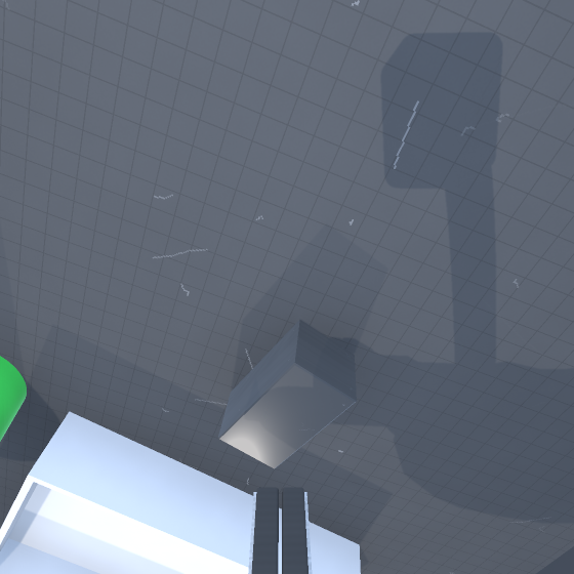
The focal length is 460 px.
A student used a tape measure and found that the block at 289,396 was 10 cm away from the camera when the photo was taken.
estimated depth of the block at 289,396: 10 cm
